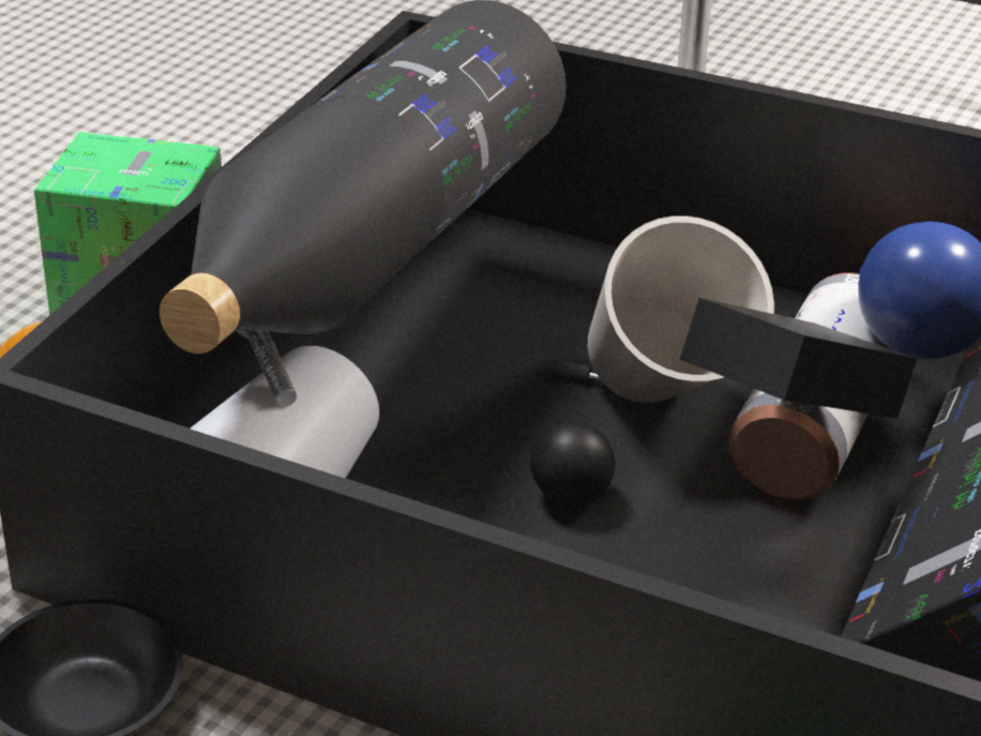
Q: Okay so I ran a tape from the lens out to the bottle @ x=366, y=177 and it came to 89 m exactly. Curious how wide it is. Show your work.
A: 89 m can't be right, so I'll go by the picture.
Depth ≈ 88.6 cm
Edges: (296, 117), (418, 251)
Span in pixels = √((418 - 296)² + (251 - 117)²) = 181 px
Focal length ≈ 1910 px
Real span = depth × span in pixels / focal length = 88.6 × 181 / 1910 = 8.4 cm
